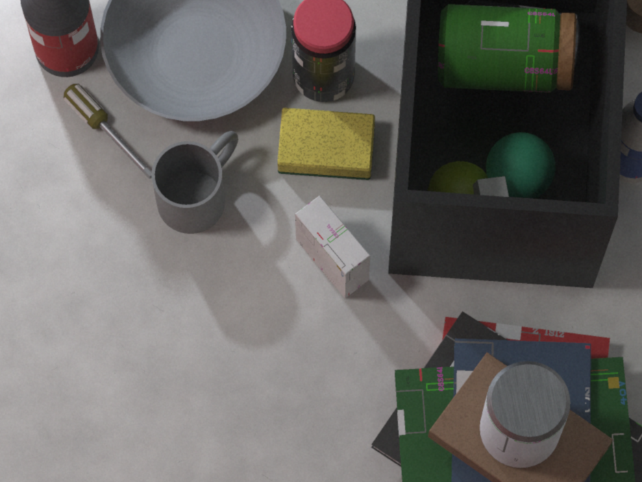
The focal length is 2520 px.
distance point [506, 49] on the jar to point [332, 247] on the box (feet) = 0.8
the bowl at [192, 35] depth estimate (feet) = 8.3
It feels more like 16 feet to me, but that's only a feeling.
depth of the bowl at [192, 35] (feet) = 8.3
